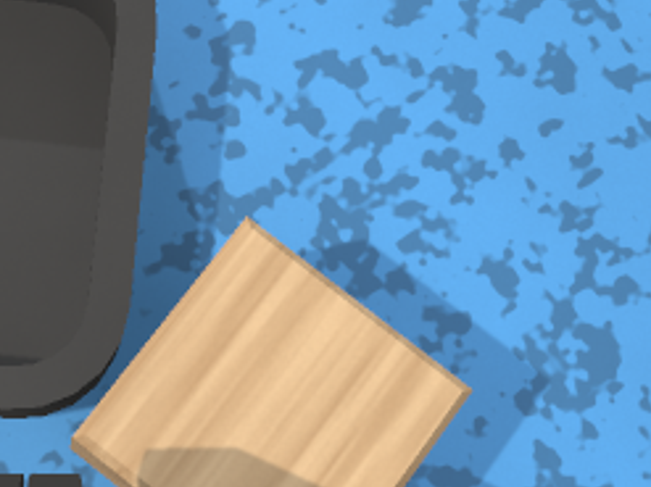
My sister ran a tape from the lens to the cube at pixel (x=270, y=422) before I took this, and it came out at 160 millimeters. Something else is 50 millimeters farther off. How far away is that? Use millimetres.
210 millimeters.
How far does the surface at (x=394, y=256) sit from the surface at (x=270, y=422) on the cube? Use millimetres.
~64 millimeters.
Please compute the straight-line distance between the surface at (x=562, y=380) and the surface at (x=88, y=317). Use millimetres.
~94 millimeters.
